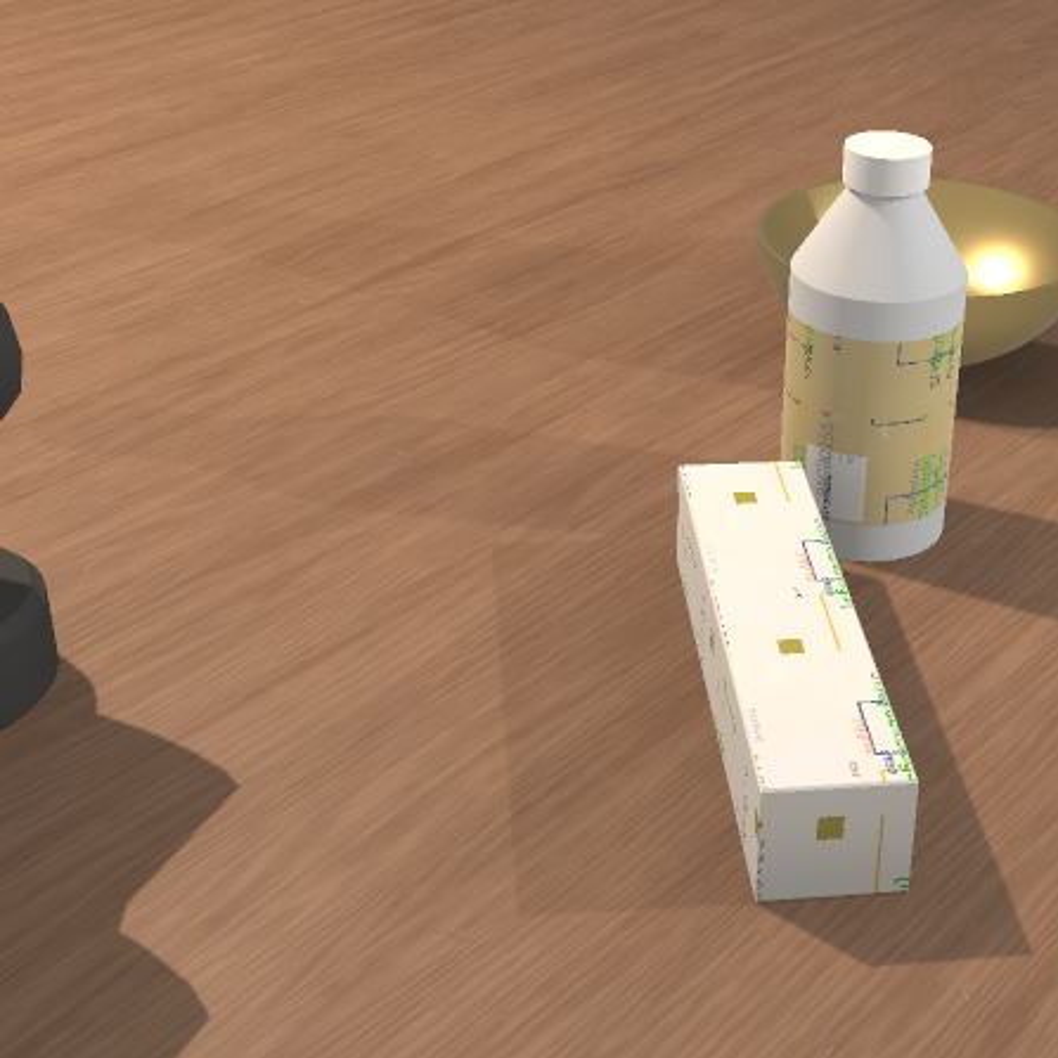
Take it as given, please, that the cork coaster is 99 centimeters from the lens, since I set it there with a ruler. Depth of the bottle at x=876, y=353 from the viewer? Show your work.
Physical span ≈ 6.1 cm
Edge pixels: (787, 338), (959, 353)
Span in pixels = √((959 - 787)² + (353 - 338)²) = 173 px
Focal length ≈ 1930 px
Depth = focal length × physical span / span in pixels = 1930 × 6.1 / 173 = 68.1 cm
